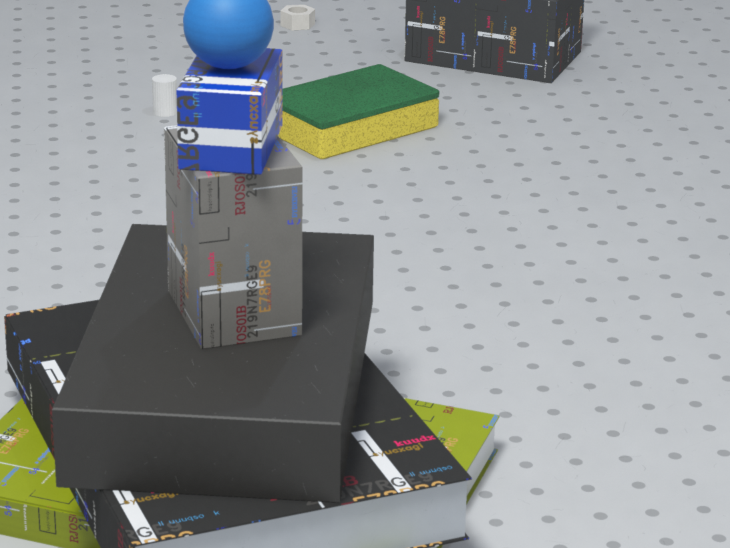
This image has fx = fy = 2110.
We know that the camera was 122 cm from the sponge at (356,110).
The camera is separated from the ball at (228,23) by 78 cm.
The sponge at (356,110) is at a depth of 122 cm.
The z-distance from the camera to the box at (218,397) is 79 cm.
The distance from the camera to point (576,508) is 88 cm.
